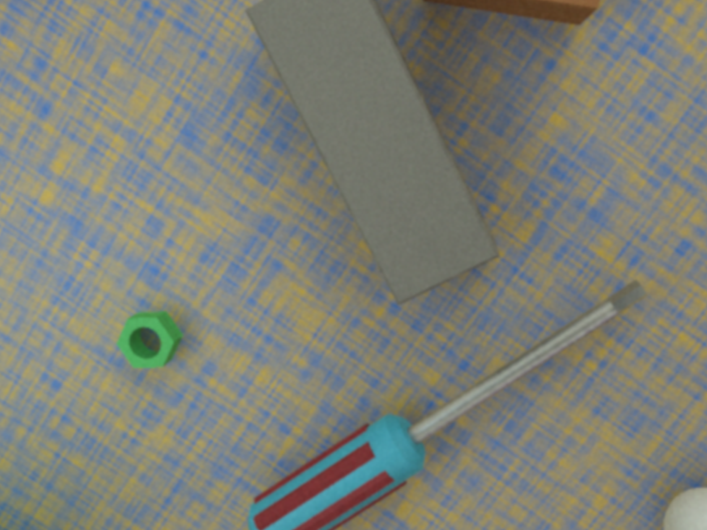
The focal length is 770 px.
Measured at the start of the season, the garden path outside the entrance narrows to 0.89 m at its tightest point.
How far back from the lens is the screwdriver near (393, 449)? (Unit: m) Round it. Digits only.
0.23
